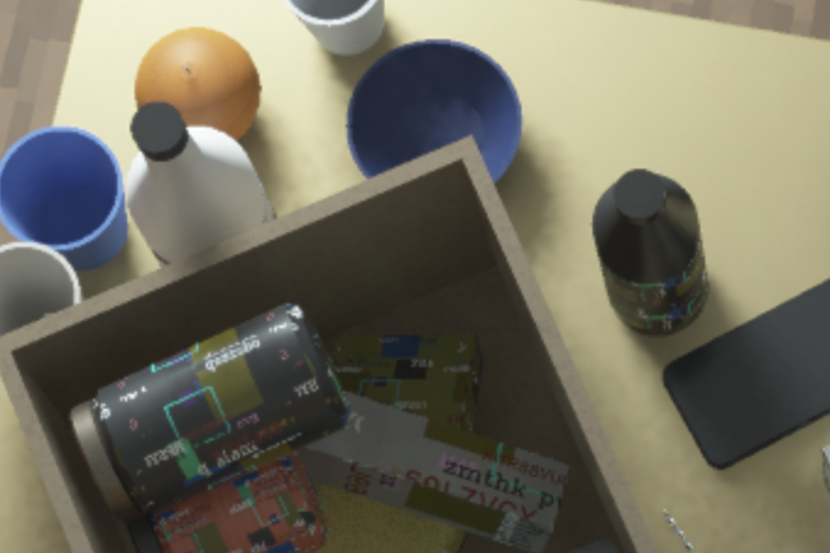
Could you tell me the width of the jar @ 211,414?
~0.08 m
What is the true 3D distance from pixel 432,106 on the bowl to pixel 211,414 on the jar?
~0.36 m
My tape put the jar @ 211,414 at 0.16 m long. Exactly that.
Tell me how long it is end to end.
0.16 m
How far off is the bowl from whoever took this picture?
~2.84 m
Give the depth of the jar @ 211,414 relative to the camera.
~2.53 m
